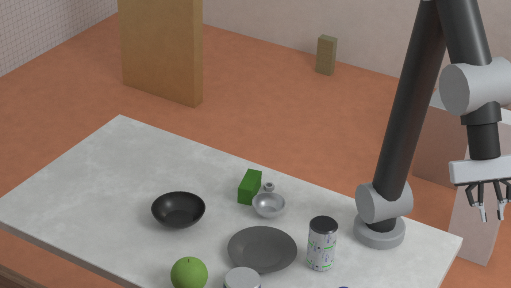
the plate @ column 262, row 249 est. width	0.5 feet.
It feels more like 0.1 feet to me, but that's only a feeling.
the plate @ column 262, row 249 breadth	0.5 feet.
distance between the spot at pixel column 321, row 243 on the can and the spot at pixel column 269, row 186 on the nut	1.1 feet.
